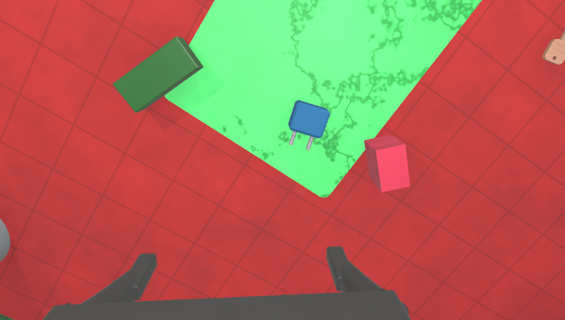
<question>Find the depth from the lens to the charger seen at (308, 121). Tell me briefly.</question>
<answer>The depth of the charger seen at (308, 121) is 313 millimeters.</answer>
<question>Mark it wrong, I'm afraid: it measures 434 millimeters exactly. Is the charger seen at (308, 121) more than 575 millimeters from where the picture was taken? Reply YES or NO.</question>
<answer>NO</answer>
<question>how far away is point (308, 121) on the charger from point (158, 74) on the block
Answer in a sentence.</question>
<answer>The straight-line distance between point (158, 74) on the block and point (308, 121) on the charger is 208 millimeters.</answer>
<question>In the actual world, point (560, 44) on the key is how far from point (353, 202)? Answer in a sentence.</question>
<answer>As the crow flies, point (560, 44) on the key to point (353, 202) is 367 millimeters.</answer>
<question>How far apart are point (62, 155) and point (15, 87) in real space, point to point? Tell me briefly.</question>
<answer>Point (62, 155) and point (15, 87) are 112 millimeters apart.</answer>
